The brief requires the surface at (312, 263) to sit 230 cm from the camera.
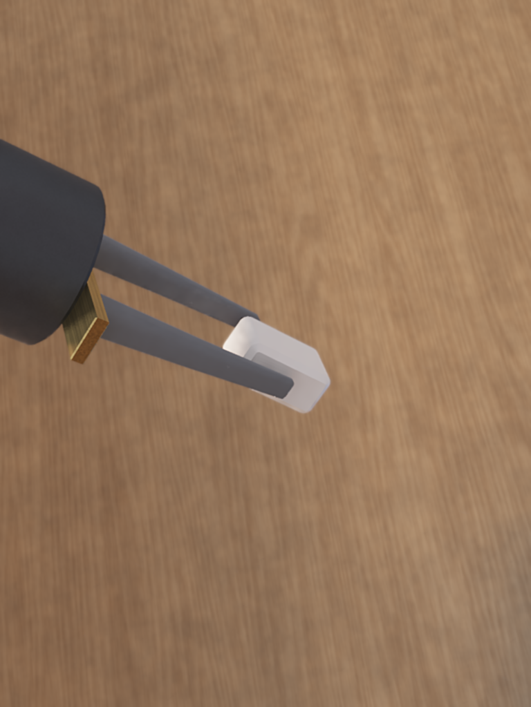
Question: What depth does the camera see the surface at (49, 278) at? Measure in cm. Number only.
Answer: 40.7

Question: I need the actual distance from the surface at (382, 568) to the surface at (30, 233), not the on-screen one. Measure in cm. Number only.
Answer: 139

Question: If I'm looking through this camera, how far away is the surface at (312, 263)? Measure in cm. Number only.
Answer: 196.3

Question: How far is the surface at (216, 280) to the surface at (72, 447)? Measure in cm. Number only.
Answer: 40.5

